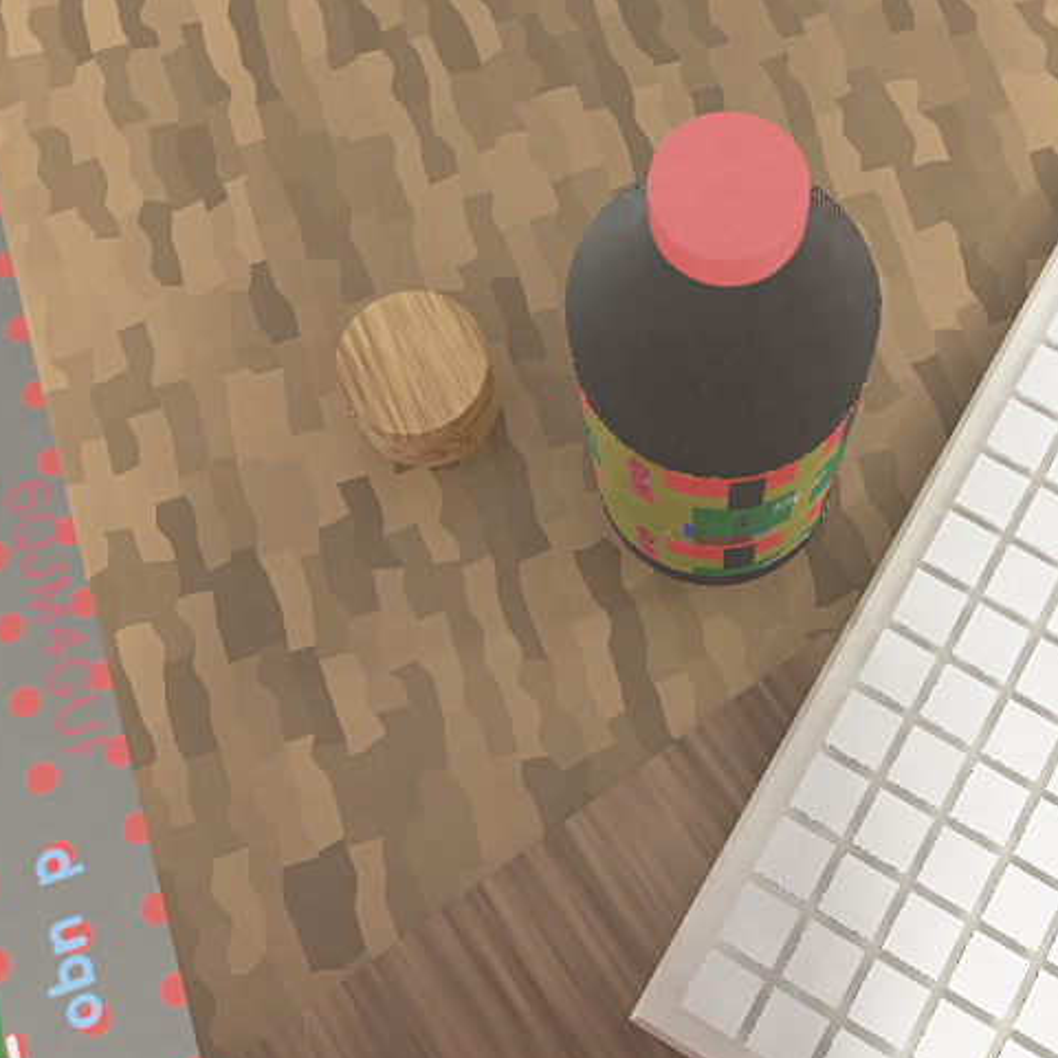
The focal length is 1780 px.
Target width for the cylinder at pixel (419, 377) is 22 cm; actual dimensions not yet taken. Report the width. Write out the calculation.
Depth ≈ 49.3 cm
Endpoints: (348, 402), (490, 355)
Apparent size = √((490 - 348)² + (402 - 355)²) = 150 px
Actual size = depth × apparent size / focal length = 49.3 × 150 / 1780 = 4.2 cm
